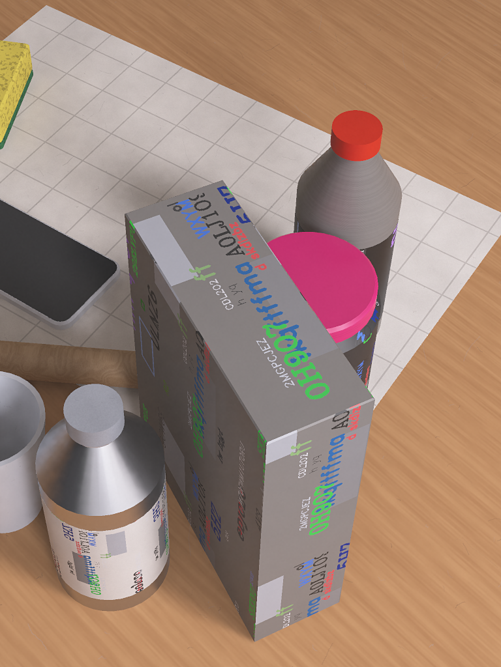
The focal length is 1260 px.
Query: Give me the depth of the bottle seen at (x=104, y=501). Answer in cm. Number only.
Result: 65.1
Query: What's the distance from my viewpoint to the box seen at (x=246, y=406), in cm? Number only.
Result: 57.8
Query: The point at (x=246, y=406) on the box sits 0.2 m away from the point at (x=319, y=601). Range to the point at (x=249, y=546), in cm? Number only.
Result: 65.9
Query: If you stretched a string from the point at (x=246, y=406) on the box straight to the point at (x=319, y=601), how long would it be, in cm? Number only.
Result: 20
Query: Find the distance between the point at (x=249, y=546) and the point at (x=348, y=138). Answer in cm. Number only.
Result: 24.5
